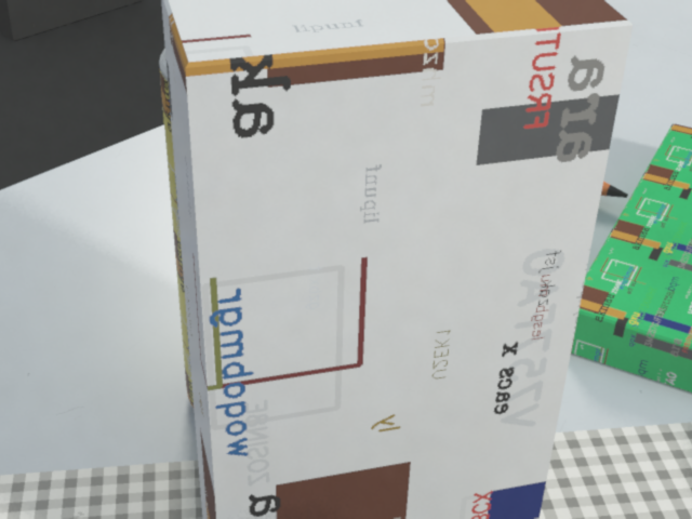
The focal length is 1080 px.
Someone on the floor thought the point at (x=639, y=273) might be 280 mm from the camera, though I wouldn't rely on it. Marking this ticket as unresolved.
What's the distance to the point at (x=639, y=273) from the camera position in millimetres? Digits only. 414
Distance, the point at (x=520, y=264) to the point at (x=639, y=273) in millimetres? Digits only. 179
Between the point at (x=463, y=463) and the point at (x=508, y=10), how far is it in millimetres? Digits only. 122
